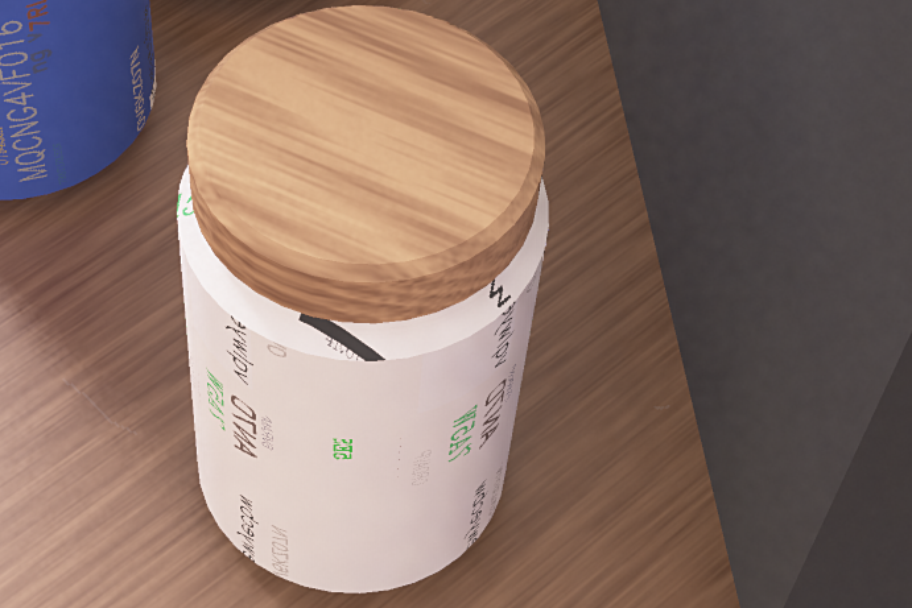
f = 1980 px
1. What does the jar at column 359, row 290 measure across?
about 0.059 meters
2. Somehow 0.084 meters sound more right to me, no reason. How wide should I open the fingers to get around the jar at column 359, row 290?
about 0.059 meters
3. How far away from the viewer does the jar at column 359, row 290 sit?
about 0.304 meters
